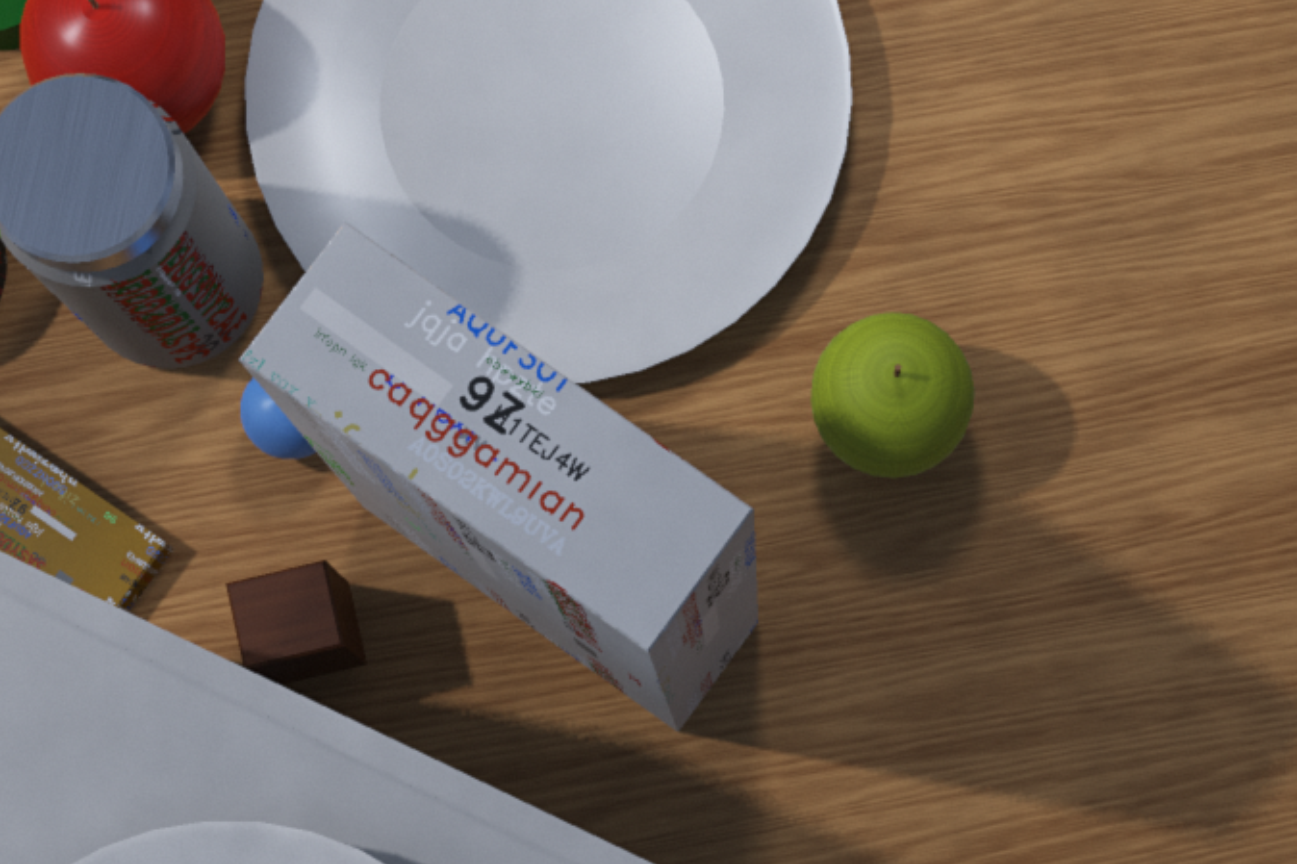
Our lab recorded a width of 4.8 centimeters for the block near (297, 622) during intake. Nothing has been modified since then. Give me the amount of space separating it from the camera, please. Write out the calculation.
True size = 4.8 cm (from the question)
Opposite edges: (236, 637), (355, 610)
Size in the image = √((355 - 236)² + (637 - 610)²) = 122 px
Focal length ≈ 2160 px
Distance = focal length · true size / size in the image = 2160 · 4.8 / 122 = 85.0 cm
